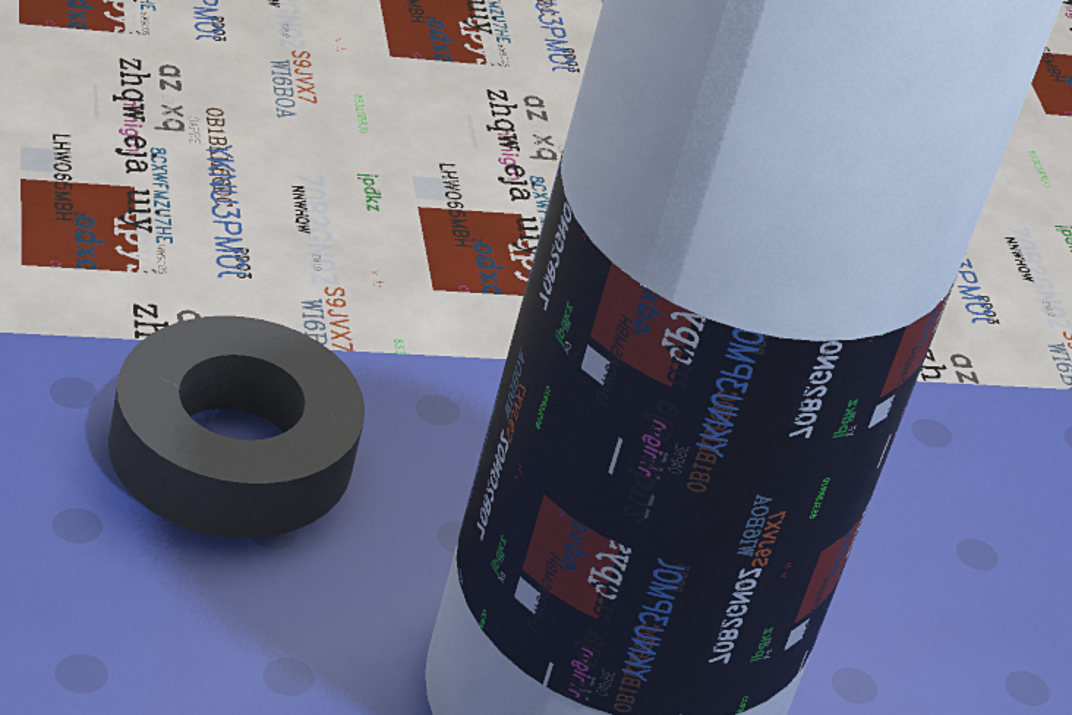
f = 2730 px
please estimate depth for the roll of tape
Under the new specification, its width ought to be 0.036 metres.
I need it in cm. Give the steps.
Real size ≈ 6.1 cm
Edges: (115, 404), (357, 449)
Apparent size = √((357 - 115)² + (449 - 404)²) = 246 px
Depth = focal length × real size / apparent size = 2730 × 6.1 / 246 = 67.7 cm
